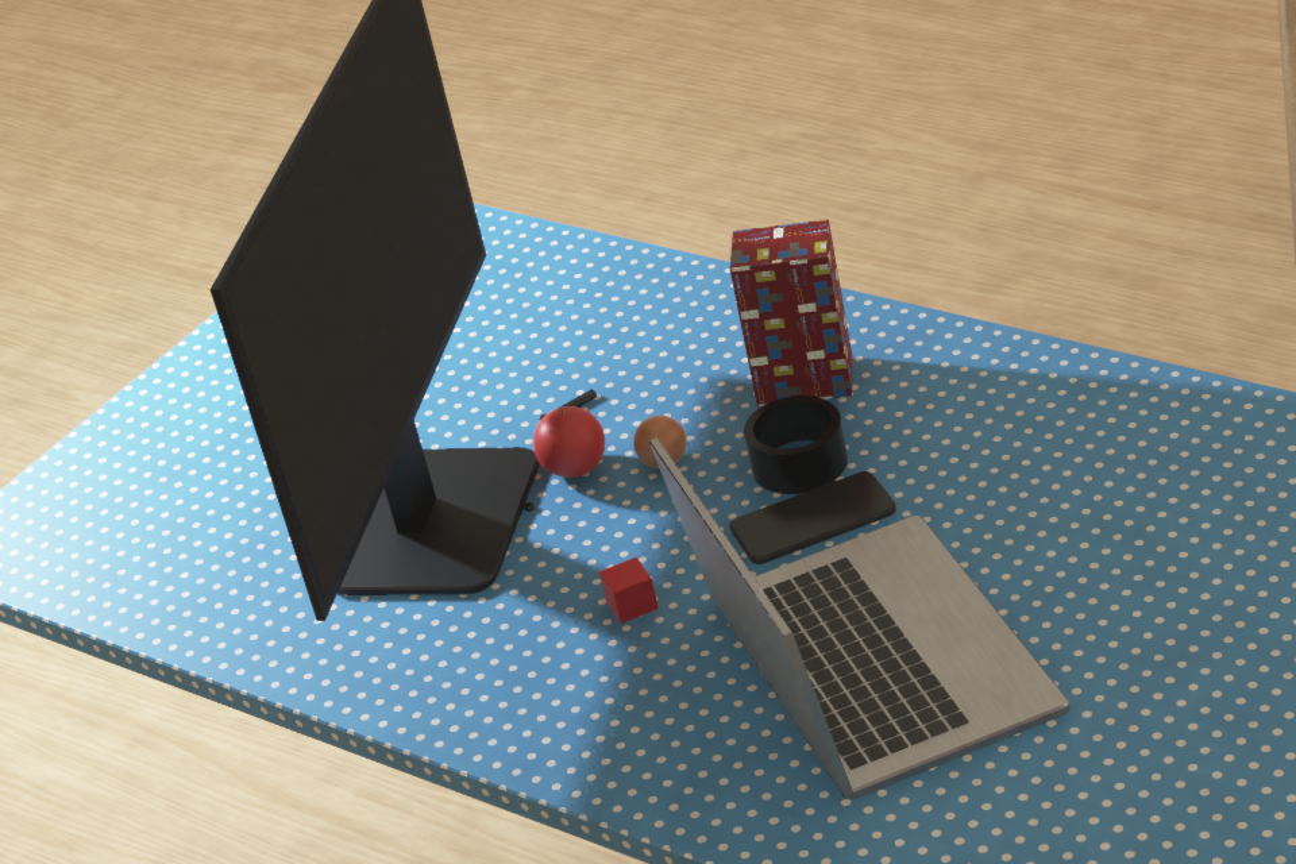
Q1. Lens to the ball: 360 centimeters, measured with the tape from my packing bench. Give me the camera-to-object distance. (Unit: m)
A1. 3.6 m

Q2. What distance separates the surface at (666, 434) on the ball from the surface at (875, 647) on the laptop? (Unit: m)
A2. Around 0.46 m

